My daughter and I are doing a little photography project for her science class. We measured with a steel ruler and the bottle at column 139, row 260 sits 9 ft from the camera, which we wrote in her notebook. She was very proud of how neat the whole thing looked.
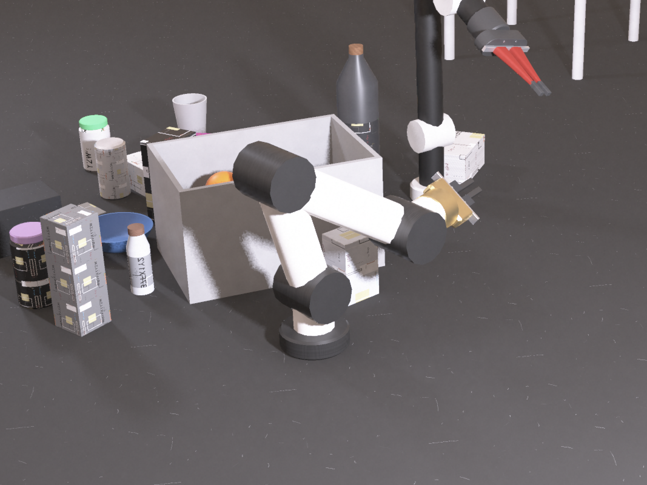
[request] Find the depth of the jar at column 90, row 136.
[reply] 11 ft
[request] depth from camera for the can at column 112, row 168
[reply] 10.5 ft
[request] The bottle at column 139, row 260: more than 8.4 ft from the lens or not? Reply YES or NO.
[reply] YES
